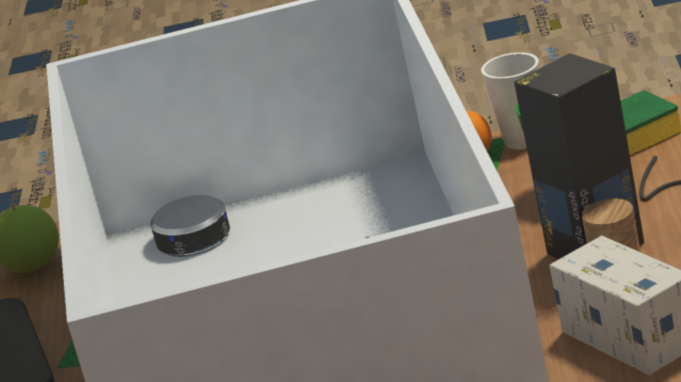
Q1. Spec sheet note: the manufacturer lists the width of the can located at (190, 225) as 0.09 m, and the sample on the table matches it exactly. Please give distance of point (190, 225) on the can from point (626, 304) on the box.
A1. Straight line: 0.64 m.

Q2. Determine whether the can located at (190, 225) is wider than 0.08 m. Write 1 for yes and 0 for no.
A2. 1

